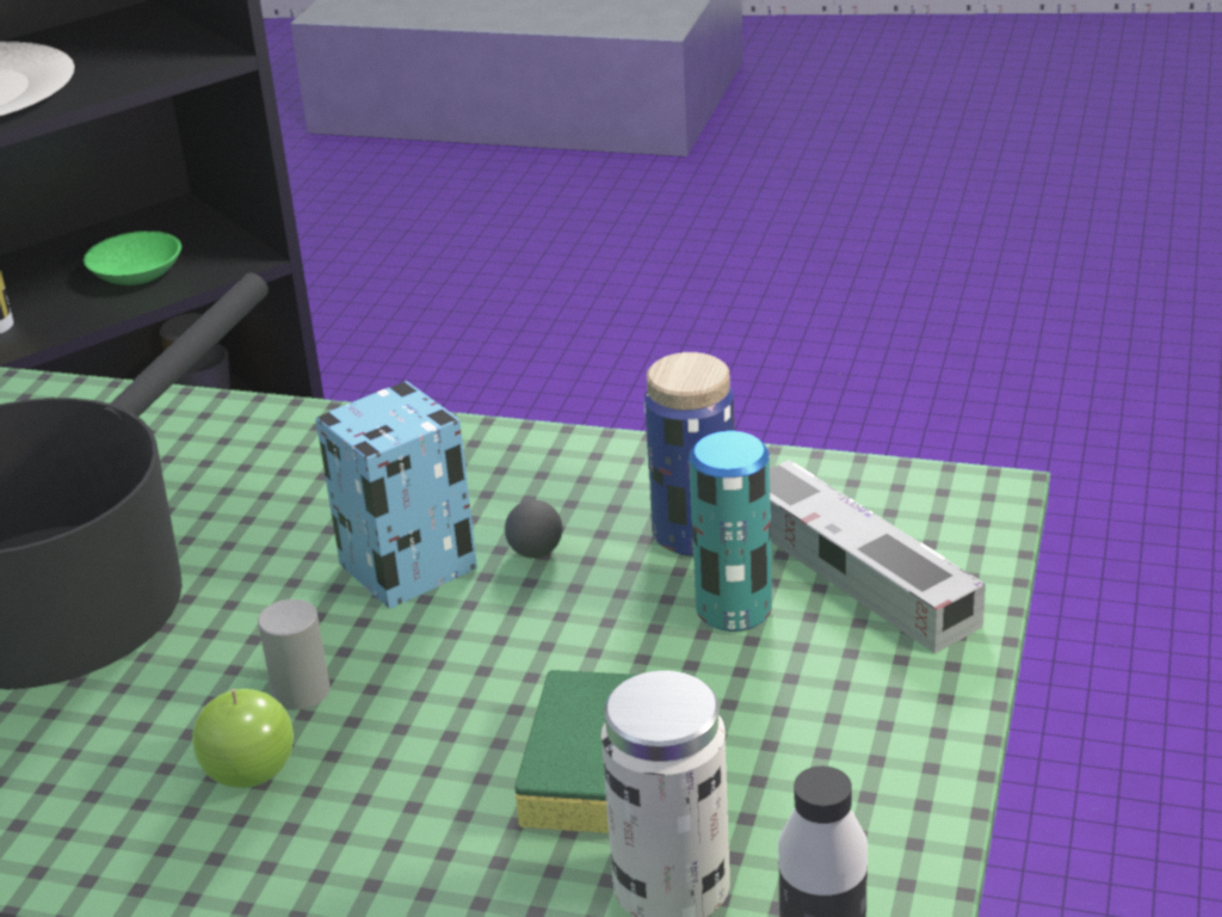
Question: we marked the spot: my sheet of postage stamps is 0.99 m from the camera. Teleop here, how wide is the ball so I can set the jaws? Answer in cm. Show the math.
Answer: Depth ≈ 140.4 cm
Endpoints: (513, 549), (554, 507)
Size in the image = √((554 − 513)² + (549 − 507)²) = 59 px
Focal length ≈ 1940 px
Physical size = depth × size in the image / focal length = 140.4 × 59 / 1940 = 4.3 cm
